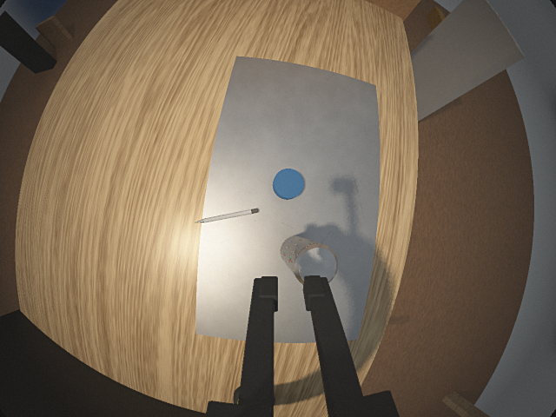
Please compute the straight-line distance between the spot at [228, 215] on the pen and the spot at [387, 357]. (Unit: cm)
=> 177.1cm
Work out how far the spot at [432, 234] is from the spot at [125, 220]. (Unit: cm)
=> 181cm
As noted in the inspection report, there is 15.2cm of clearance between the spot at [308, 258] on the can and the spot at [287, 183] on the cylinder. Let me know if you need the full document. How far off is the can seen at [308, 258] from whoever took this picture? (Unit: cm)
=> 23cm
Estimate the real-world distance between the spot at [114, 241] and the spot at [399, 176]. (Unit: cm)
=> 59.5cm
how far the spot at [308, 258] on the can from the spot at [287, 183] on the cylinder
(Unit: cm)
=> 15.2cm
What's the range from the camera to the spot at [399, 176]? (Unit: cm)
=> 40cm
